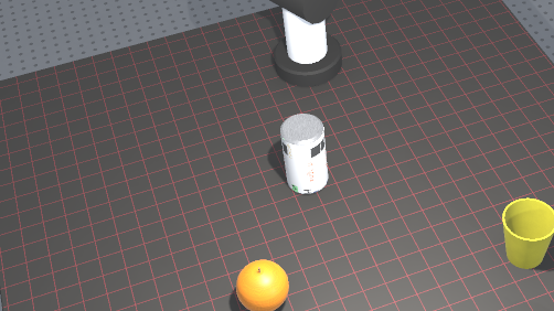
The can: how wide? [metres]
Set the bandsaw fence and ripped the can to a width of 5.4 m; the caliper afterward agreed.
About 0.06 m, going by the photo. Is 5.4 m a typo?
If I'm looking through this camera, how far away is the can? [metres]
1.41 m.
